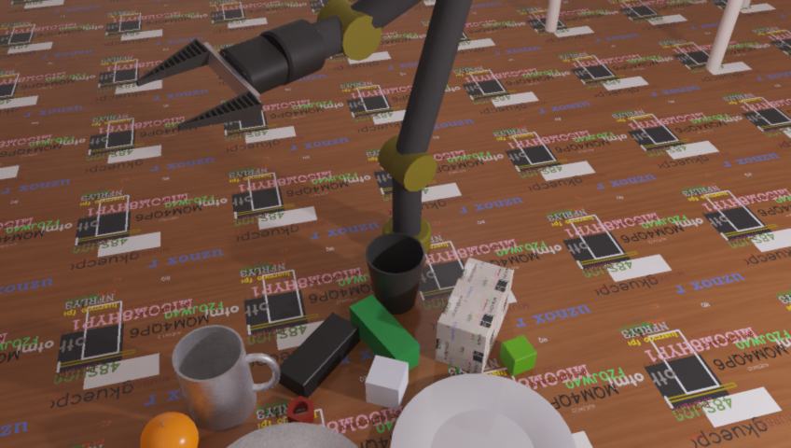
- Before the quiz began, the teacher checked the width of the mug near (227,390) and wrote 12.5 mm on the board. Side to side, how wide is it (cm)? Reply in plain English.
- That 12.5 mm doesn't fit this picture. I'd estimate 12.5 centimetres.
